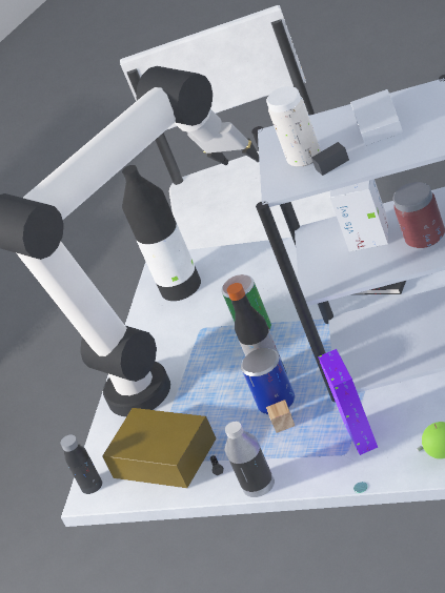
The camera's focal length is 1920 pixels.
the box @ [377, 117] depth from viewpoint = 331 cm.
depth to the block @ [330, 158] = 327 cm.
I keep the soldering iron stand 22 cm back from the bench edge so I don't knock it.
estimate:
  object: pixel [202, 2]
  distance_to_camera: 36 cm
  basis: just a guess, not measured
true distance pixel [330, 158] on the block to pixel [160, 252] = 67 cm.
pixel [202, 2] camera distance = 662 cm.
